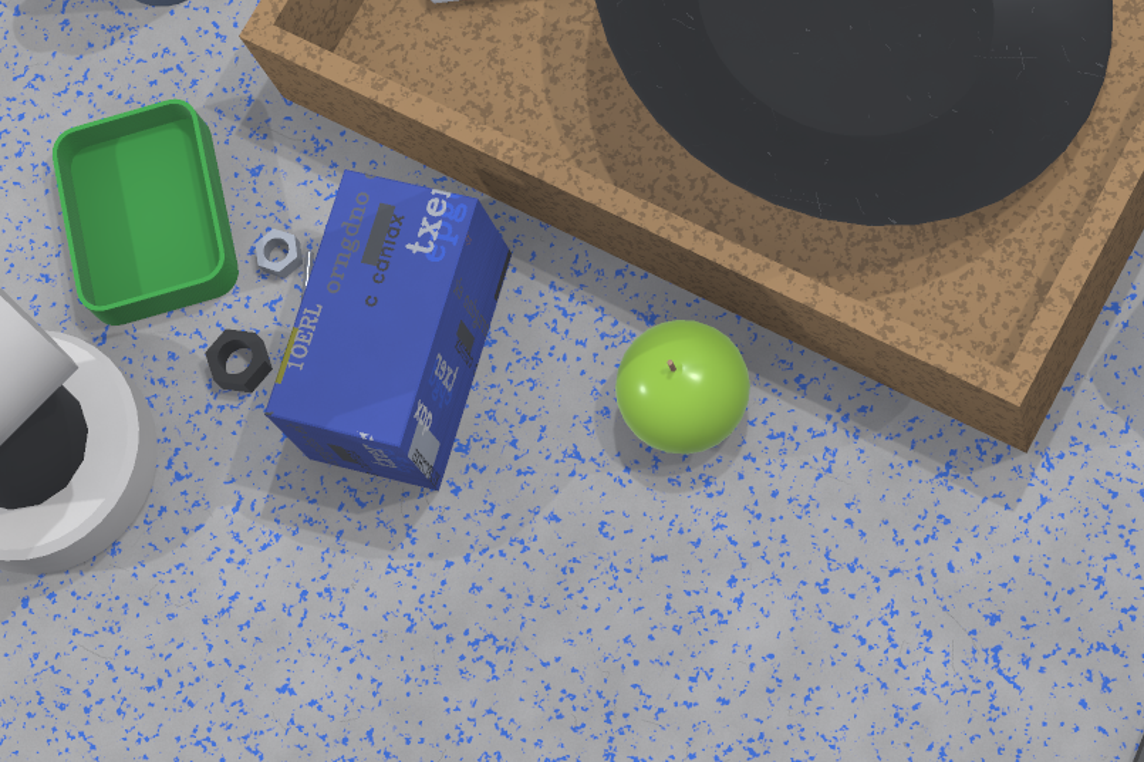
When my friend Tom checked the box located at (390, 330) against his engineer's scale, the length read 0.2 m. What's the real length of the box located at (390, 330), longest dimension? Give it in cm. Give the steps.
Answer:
True size = 20.0 cm (your figure)
Answer: 20.0 cm
